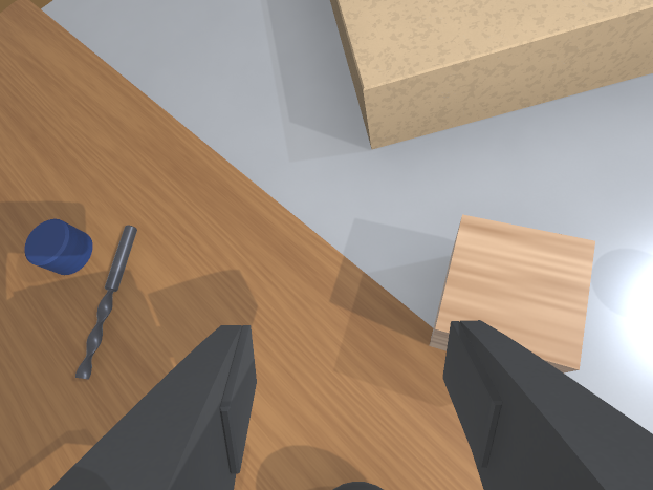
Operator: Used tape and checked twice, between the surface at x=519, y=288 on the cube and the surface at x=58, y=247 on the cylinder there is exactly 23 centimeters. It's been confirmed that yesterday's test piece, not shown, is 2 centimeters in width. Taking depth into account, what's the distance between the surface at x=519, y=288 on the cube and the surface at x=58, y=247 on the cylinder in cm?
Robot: It comes to 23 centimetres.
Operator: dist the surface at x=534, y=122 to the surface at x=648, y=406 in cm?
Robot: Straight line: 14.4 centimetres.
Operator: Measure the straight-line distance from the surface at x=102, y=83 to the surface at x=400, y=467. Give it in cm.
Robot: It comes to 31.4 centimetres.
